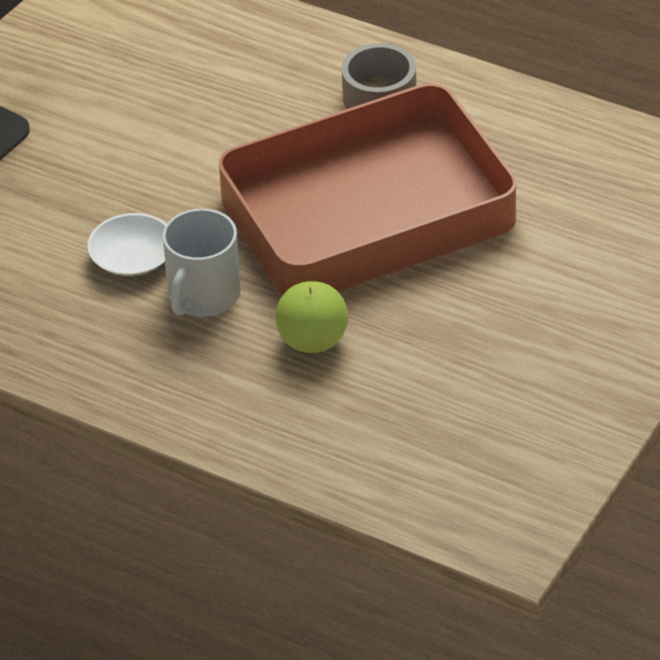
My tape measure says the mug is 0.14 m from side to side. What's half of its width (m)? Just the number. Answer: 0.07
